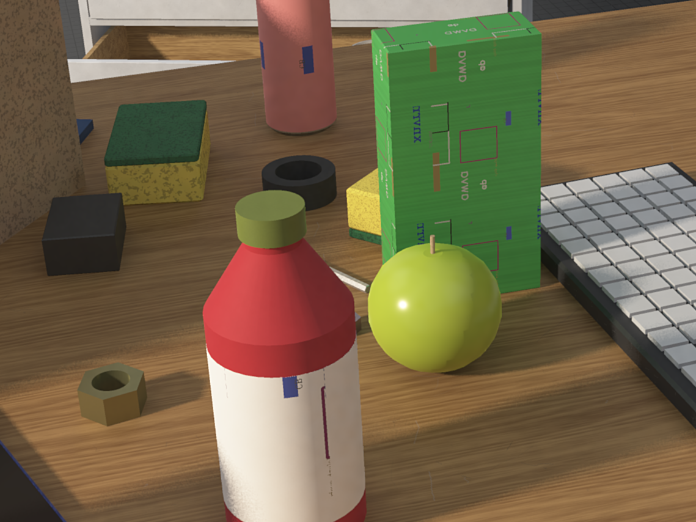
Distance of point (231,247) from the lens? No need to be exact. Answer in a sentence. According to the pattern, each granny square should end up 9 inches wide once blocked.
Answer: It's roughly 39 inches from the lens.
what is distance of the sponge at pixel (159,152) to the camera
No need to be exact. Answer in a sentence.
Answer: I'd estimate 41 inches.
